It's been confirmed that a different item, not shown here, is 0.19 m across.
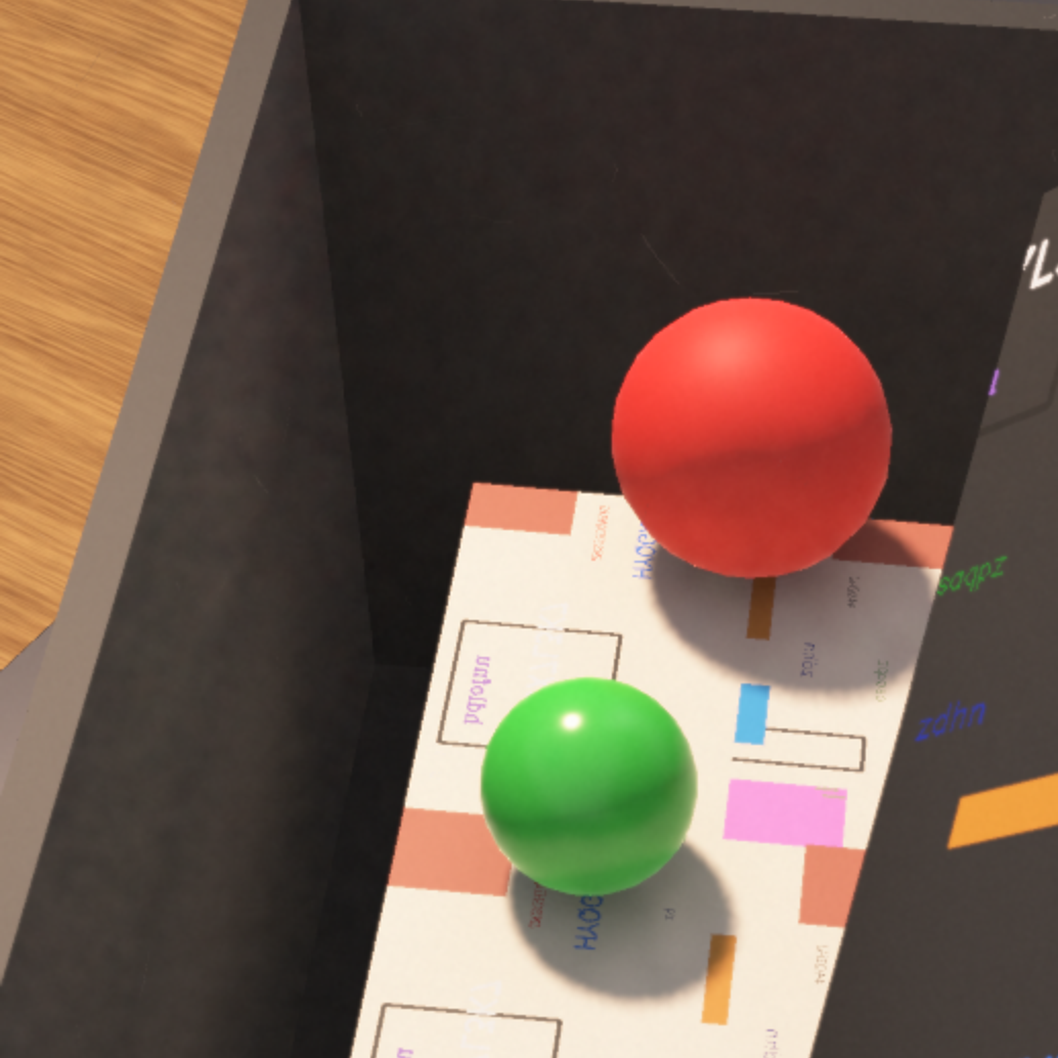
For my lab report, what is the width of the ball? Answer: About 0.041 m.
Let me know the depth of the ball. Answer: About 0.585 m.
